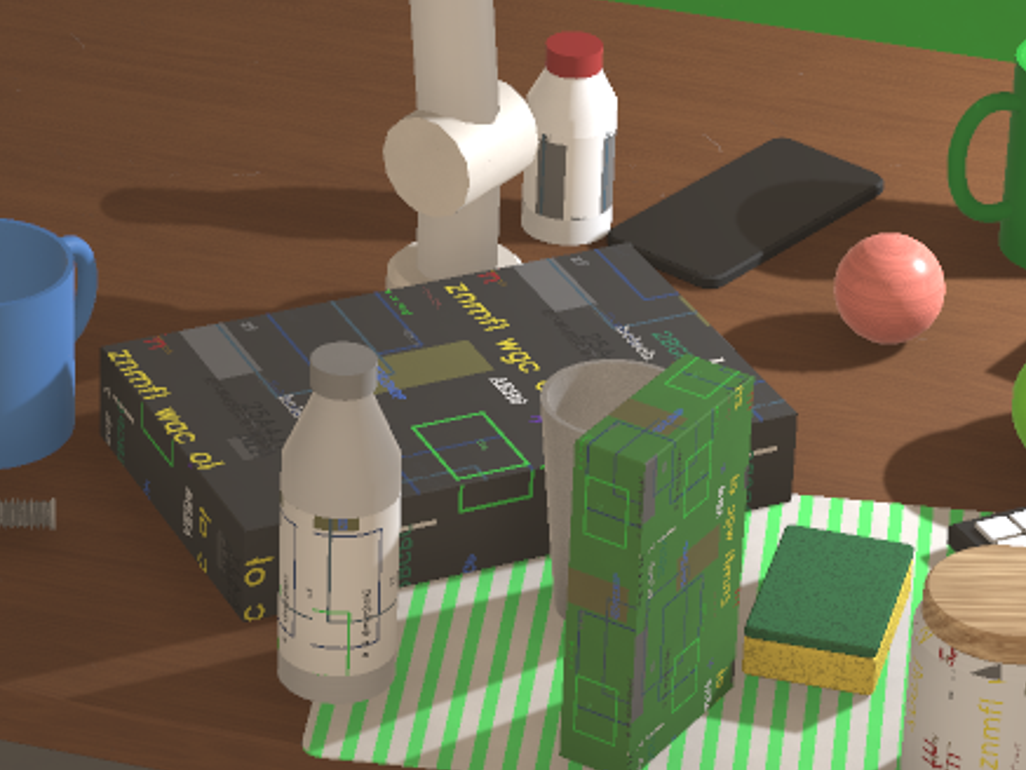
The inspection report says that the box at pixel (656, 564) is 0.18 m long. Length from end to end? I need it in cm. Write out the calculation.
Physical span = 18.0 cm, as given
So the length is 18.0 cm.
